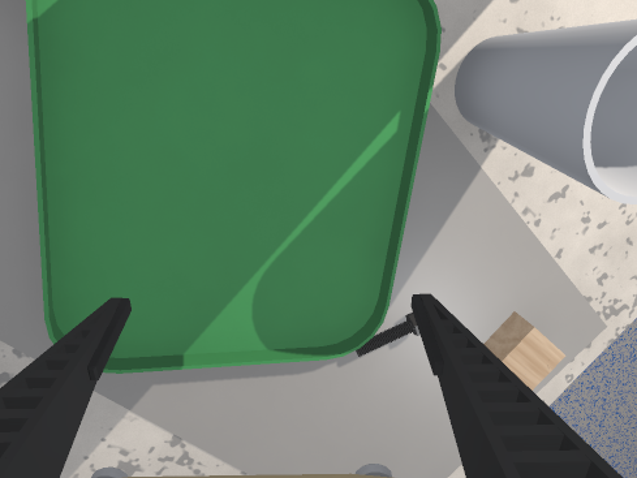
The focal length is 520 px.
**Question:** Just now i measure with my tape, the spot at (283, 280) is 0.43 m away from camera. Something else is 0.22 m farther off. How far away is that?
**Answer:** 0.65 m

